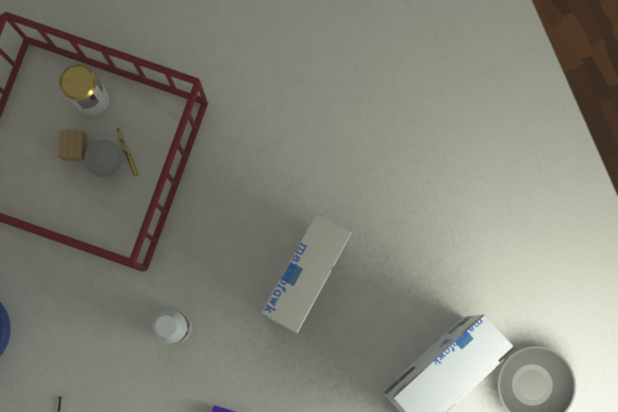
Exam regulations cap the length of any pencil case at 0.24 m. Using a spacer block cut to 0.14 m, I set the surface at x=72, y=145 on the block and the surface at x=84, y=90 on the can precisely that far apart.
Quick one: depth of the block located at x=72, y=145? 2.15 m
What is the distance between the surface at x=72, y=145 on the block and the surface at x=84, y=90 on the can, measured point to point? 0.14 m
